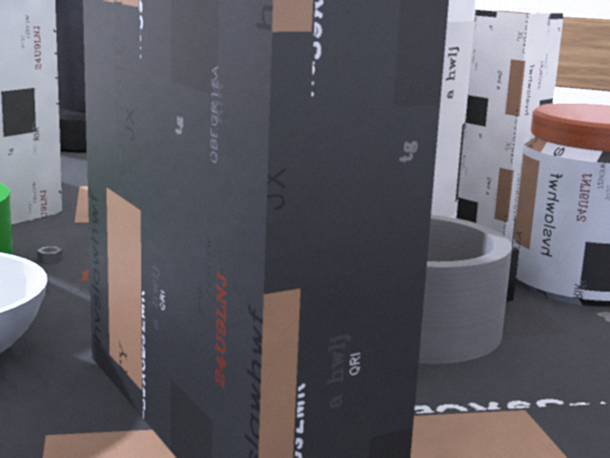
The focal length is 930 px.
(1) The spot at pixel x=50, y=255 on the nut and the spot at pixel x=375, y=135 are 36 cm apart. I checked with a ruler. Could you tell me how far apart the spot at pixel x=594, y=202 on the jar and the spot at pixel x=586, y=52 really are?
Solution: 233.9 cm
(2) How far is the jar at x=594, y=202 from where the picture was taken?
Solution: 55.3 cm
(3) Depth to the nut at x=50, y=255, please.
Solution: 60.6 cm
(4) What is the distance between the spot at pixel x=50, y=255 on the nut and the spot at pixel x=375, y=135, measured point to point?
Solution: 36 cm
